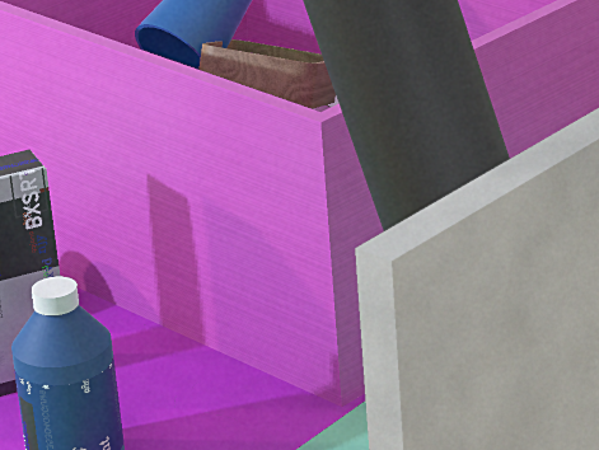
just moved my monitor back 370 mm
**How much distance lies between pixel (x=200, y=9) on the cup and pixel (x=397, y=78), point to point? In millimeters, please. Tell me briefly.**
579 mm

